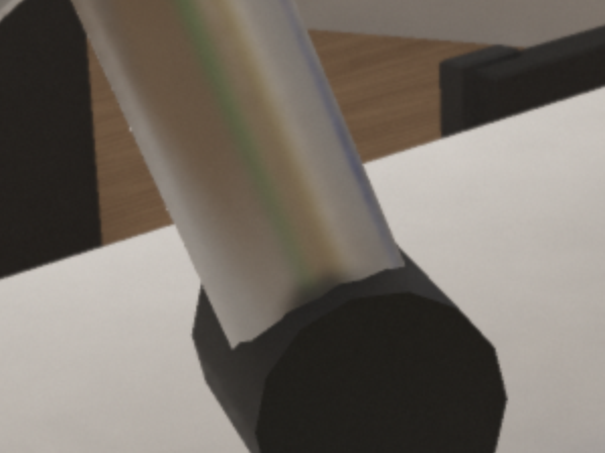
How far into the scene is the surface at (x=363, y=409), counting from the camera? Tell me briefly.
Close to 30.5in.
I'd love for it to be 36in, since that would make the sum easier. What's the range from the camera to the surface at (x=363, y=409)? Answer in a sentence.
Its depth is about 30.5in.
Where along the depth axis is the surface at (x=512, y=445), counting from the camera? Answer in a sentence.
I'd say 41.5in.
